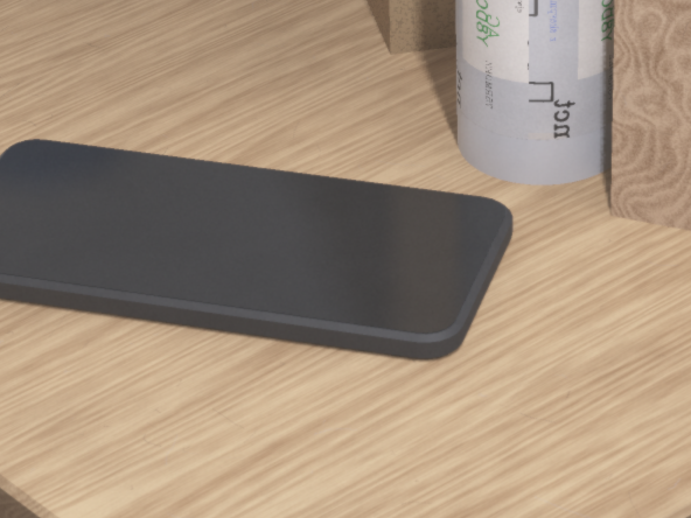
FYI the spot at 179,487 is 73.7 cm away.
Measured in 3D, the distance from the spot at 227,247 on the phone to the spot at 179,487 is 8.2 cm.
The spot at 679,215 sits 81.4 cm from the camera.
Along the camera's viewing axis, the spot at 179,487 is 73.7 cm out.
